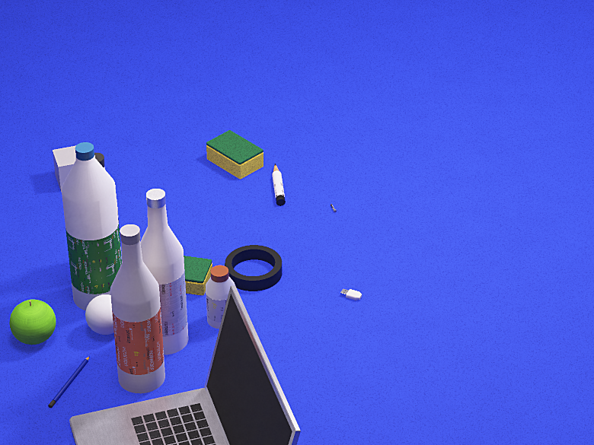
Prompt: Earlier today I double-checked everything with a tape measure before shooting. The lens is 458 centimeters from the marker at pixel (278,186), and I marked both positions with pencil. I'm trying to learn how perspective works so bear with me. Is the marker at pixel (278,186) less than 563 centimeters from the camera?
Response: Yes

